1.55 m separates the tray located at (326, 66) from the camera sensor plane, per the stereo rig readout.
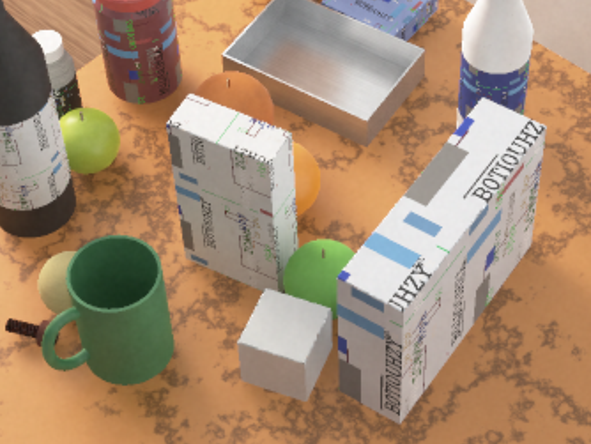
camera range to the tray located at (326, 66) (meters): 1.55
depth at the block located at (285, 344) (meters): 1.29
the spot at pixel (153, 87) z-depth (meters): 1.51
